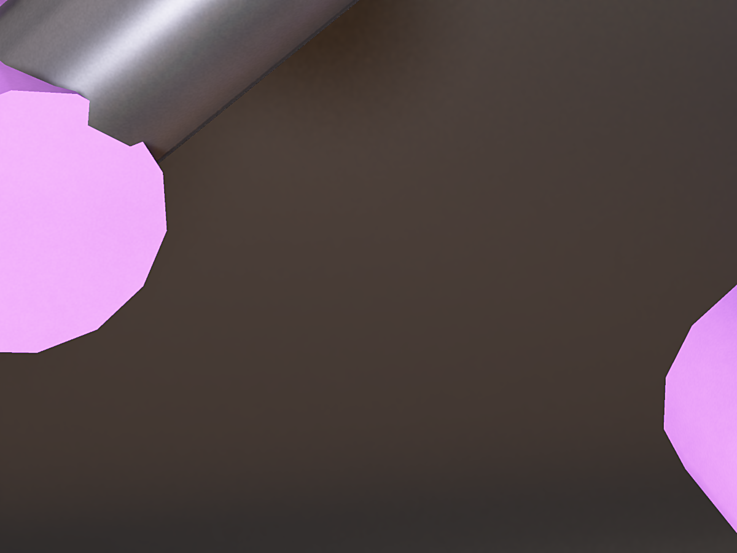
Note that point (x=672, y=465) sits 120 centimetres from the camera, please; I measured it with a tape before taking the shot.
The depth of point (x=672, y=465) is 120 centimetres.
